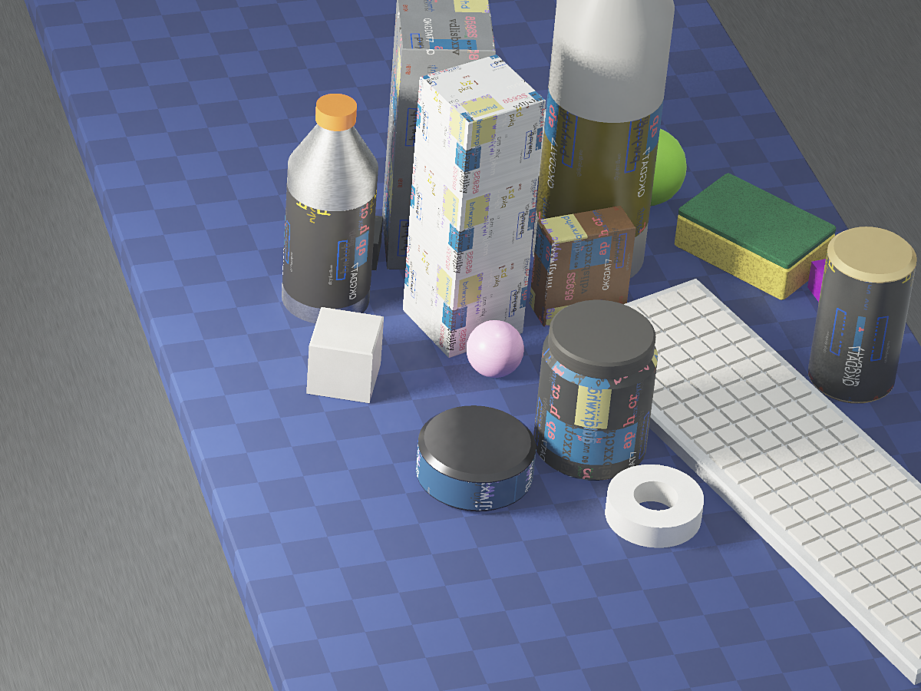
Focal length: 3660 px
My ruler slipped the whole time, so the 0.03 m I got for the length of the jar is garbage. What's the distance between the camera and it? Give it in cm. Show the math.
Actual size: about 13.0 cm
Endpoints: (584, 479), (607, 301)
Size in pixels = sqrt((607 - 584)^2 + (479 - 301)^2) = 179 px
Distance = focal length * actual size / size in pixels = 3660 * 13.0 / 179 = 265.8 cm
